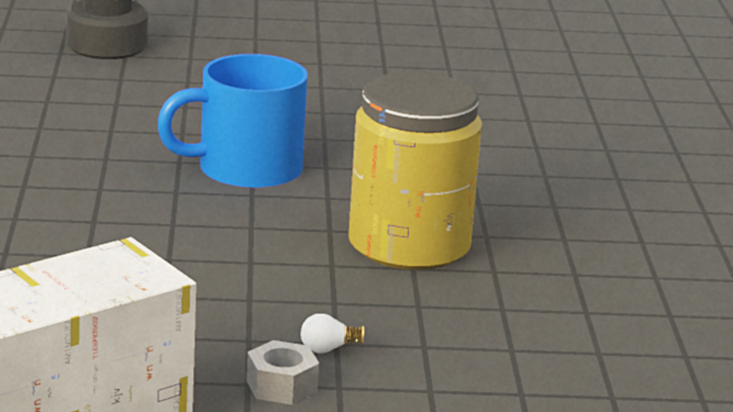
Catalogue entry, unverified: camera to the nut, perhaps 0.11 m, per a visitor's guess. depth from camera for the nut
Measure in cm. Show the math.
Real size: about 4.2 cm
Edges: (248, 371), (318, 373)
Size in pixels = sqrt((318 - 248)^2 + (373 - 371)^2) = 70 px
Focal length: about 2030 px
Distance from the camera = focal length * real size / size in pixels = 2030 * 4.2 / 70 = 121.8 cm
